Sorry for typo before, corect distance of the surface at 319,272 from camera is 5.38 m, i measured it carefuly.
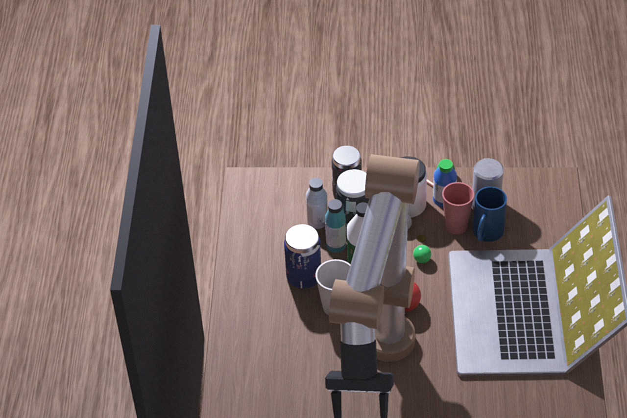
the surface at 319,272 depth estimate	5.38 m.
